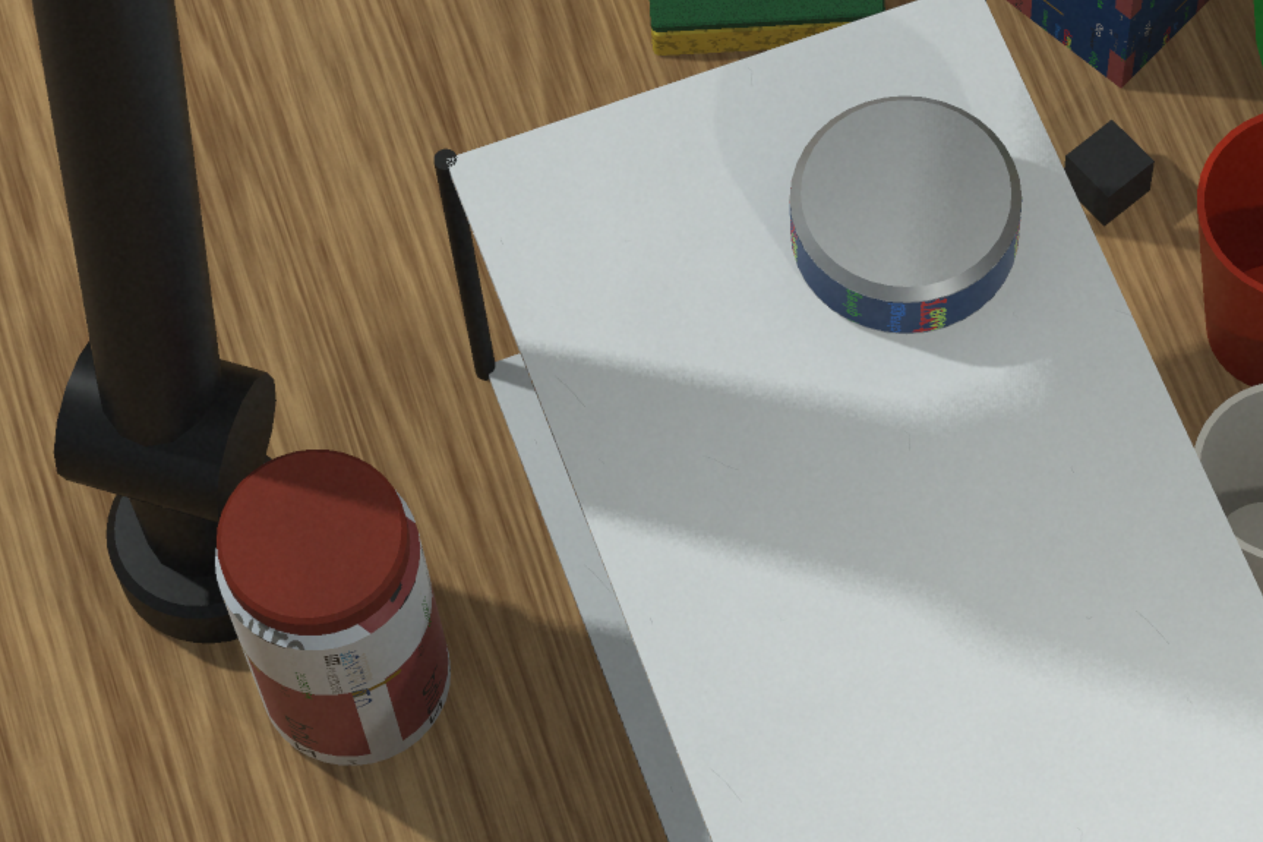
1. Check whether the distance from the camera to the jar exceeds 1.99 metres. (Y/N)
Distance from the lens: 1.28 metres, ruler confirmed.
N
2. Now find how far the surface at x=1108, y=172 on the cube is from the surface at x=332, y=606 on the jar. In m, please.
0.36 metres
